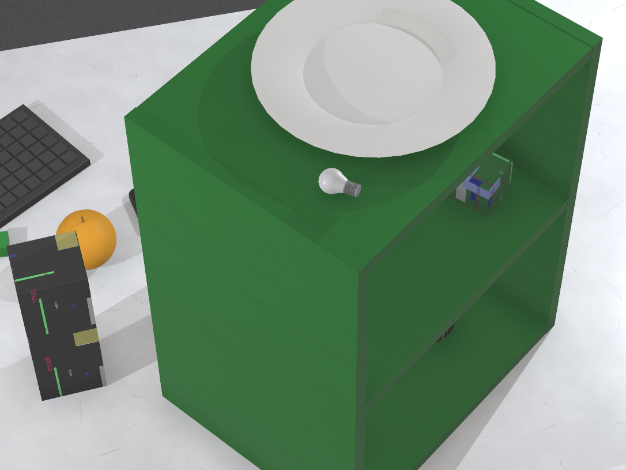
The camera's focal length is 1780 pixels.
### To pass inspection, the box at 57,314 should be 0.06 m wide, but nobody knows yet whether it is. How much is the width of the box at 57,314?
About 0.07 m across.

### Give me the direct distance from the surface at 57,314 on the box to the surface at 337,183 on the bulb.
About 0.45 m.

